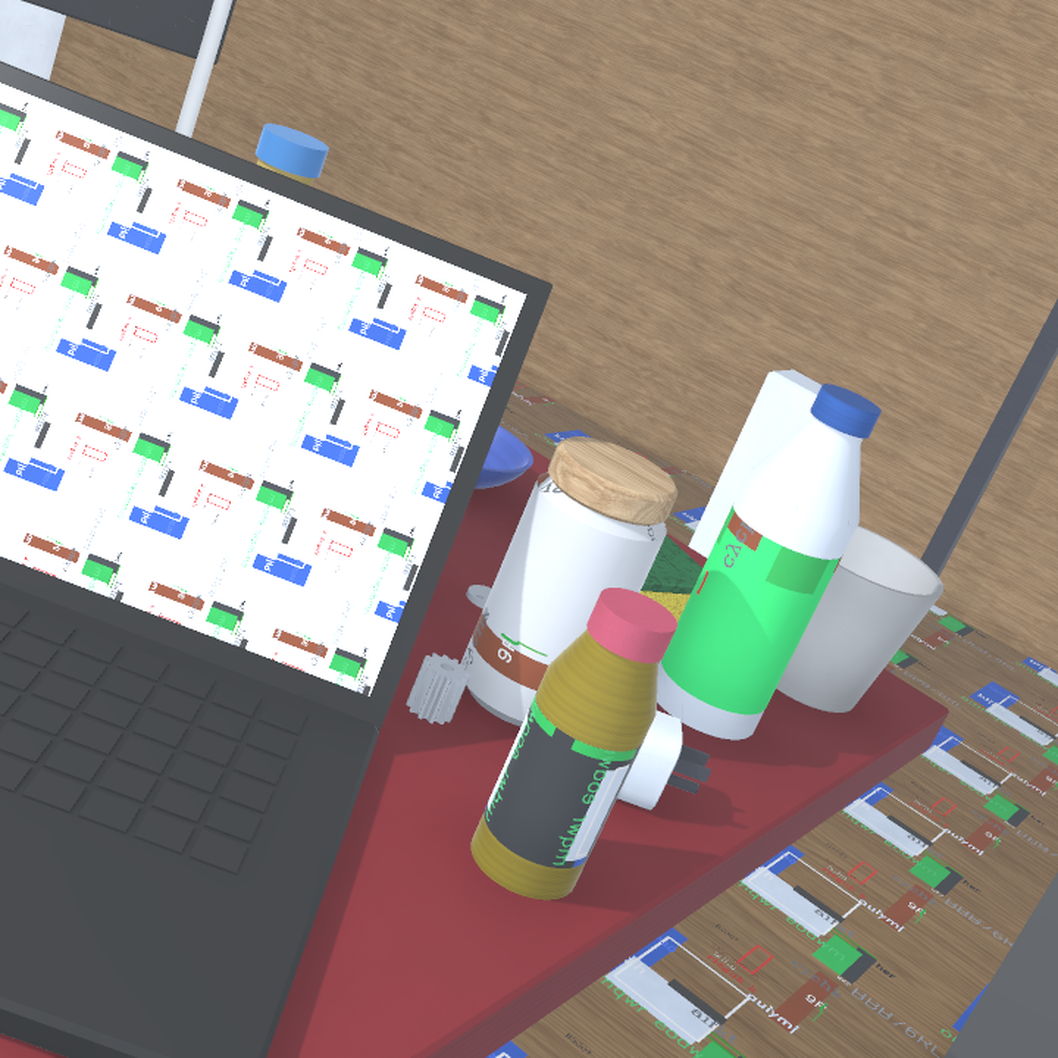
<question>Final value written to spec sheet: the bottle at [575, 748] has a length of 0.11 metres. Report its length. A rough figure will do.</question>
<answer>Based on your figure, 0.11 metres.</answer>
